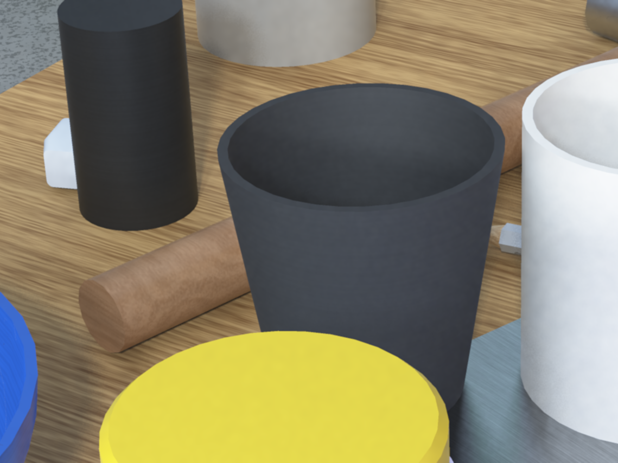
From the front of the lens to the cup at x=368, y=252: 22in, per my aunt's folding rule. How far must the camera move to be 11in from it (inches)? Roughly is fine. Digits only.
11
